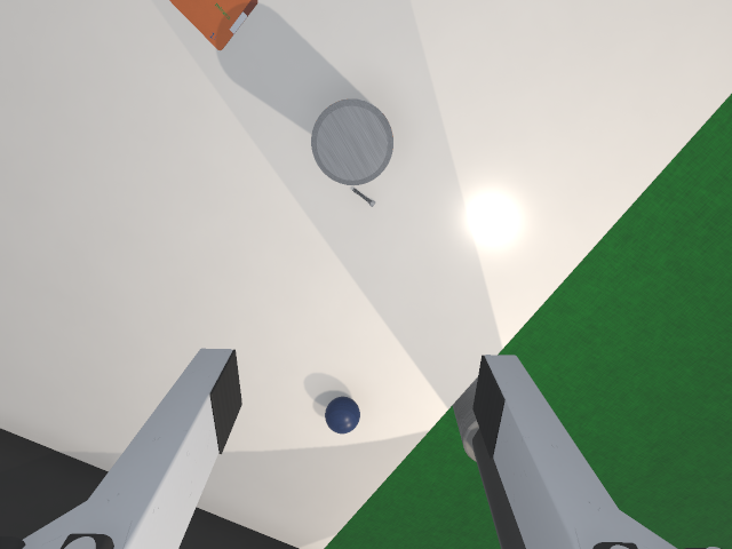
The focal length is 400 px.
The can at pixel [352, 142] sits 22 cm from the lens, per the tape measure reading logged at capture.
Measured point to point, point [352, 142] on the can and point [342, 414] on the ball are 29 cm apart.
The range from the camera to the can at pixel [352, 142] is 22 cm.
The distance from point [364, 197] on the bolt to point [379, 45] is 12 cm.
